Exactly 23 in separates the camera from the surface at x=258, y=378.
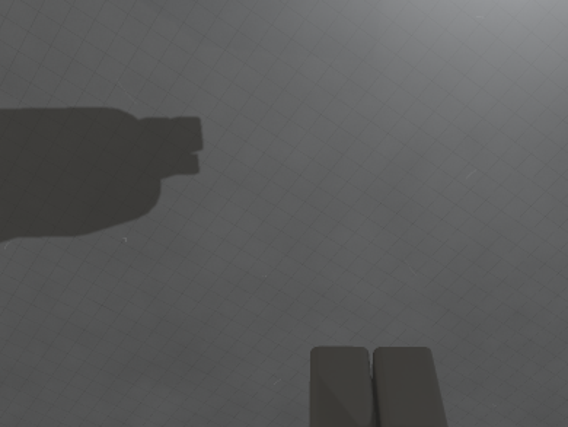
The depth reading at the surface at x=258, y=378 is 23 in.
